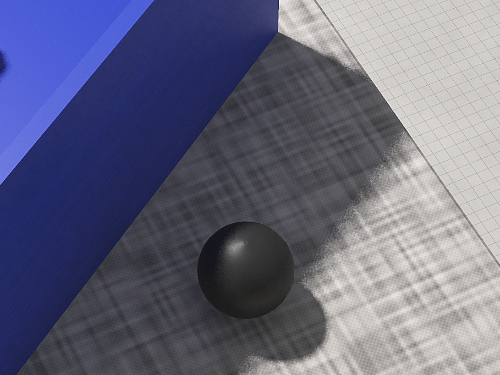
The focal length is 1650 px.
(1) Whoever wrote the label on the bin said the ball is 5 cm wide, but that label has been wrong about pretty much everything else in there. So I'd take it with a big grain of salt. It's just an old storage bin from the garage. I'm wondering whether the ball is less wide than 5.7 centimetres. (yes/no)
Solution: Yes
